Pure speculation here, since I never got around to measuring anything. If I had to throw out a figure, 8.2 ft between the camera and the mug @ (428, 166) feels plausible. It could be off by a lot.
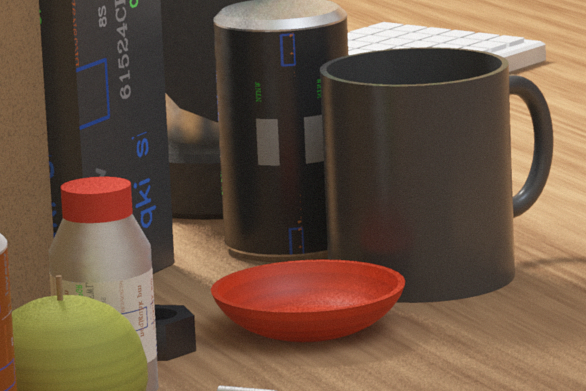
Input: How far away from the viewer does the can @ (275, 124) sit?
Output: About 5.4 ft.
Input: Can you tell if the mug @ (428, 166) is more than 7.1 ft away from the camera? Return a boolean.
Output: false
